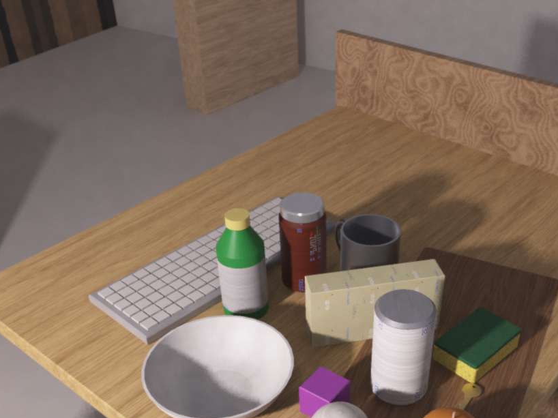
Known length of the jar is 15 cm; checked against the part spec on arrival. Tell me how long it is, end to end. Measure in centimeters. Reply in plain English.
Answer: 15 cm end to end.
